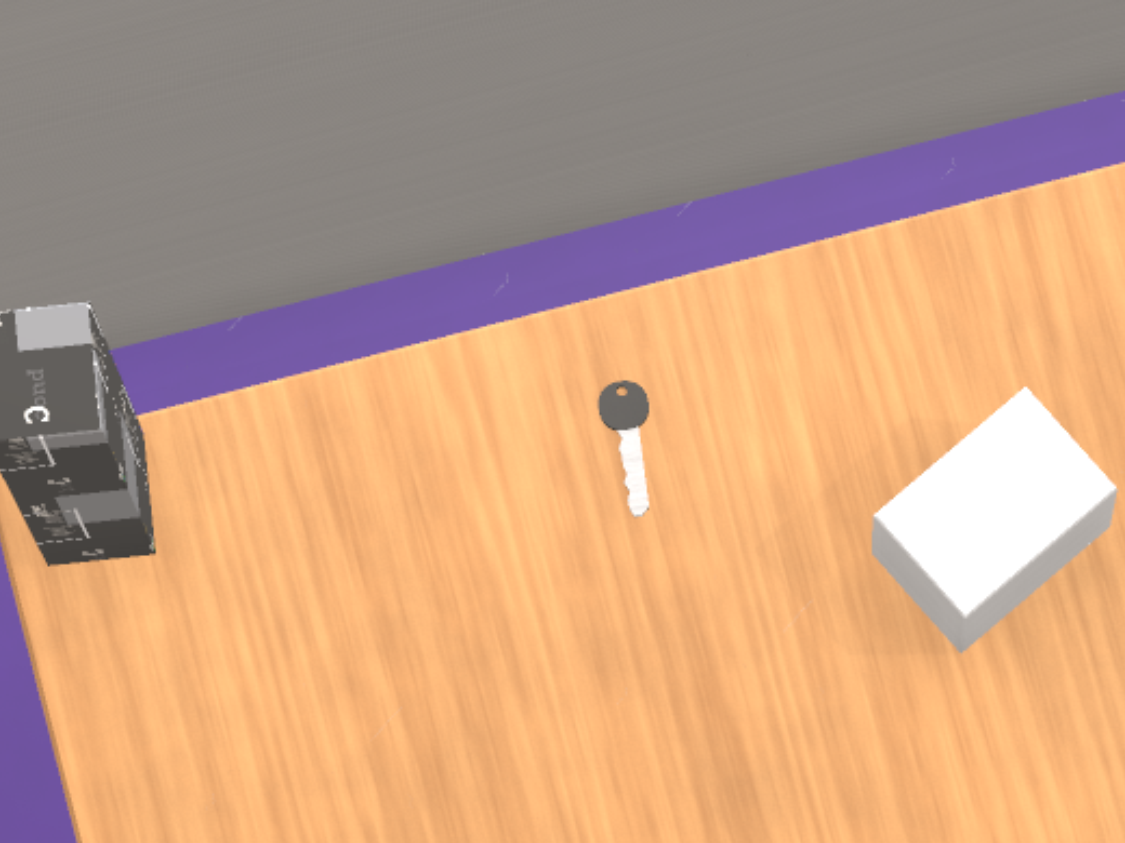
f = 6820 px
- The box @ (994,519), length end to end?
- 0.08m.
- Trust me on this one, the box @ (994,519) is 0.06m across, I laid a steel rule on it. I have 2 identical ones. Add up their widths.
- It works out to 0.12m.
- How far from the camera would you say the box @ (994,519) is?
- It's 2.59m away.
